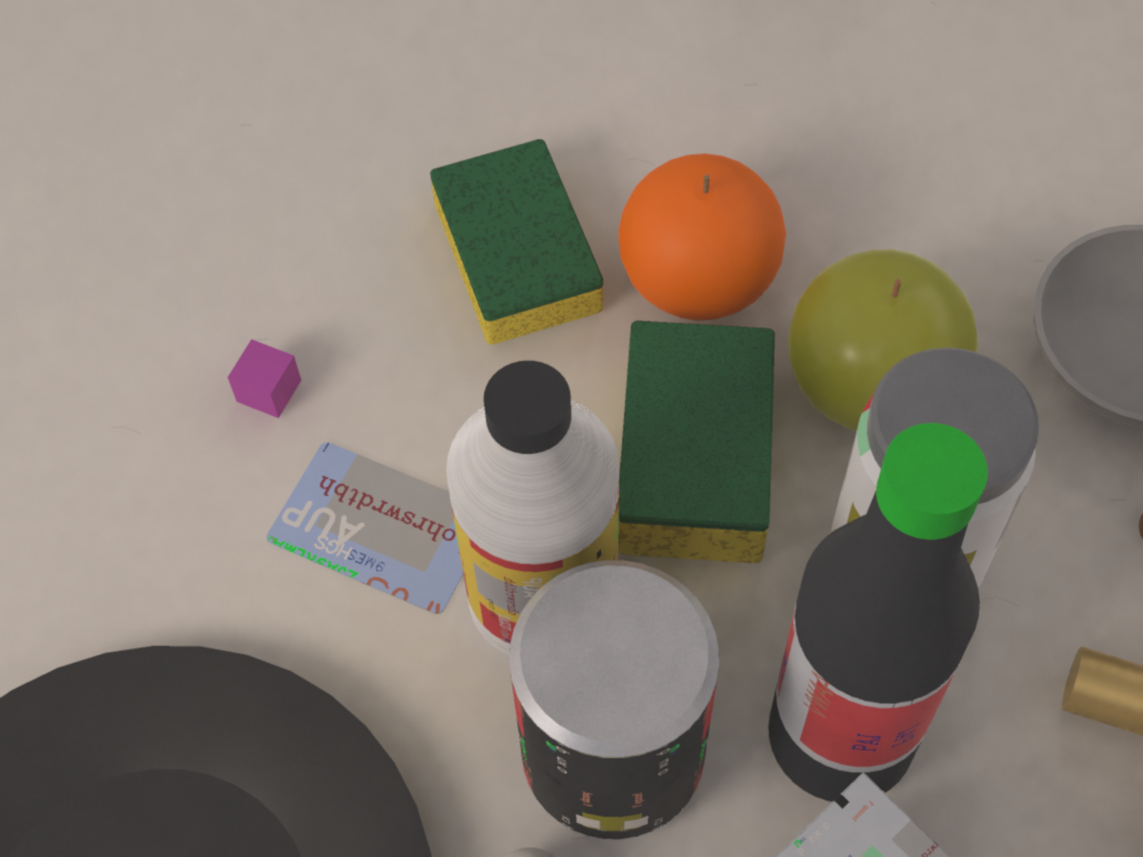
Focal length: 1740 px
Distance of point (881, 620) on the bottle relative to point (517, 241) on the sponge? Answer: roughly 307 millimeters
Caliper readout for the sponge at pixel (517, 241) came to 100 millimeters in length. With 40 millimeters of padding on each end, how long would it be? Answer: 180 millimeters
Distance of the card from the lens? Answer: roughly 831 millimeters
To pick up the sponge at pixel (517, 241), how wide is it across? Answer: roughly 66 millimeters
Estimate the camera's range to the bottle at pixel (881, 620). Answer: roughly 612 millimeters
